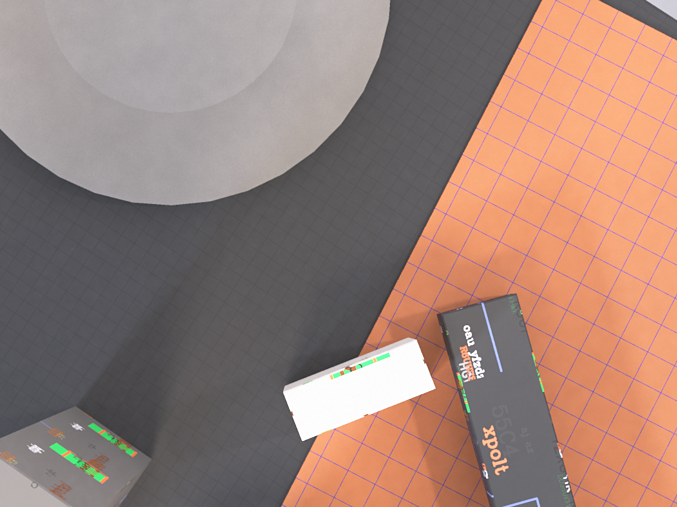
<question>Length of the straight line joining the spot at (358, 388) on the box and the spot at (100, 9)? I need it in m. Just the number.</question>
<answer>0.261</answer>
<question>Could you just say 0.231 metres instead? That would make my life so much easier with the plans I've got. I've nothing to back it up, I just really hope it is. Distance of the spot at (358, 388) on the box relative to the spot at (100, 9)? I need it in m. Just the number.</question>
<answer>0.261</answer>
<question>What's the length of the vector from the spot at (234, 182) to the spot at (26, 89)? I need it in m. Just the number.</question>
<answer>0.126</answer>
